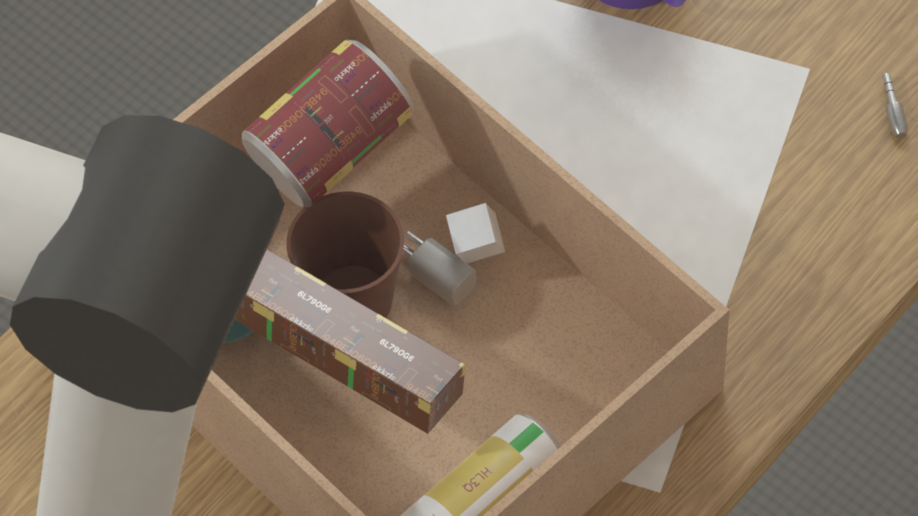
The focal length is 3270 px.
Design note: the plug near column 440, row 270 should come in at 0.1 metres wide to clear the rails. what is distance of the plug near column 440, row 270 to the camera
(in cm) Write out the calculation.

Physical size ≈ 3.1 cm
Endpoints: (423, 283), (448, 249)
Size in the image = √((448 − 423)² + (283 − 249)²) = 42 px
Depth = focal length × physical size / size in the image = 3270 × 3.1 / 42 = 241.4 cm
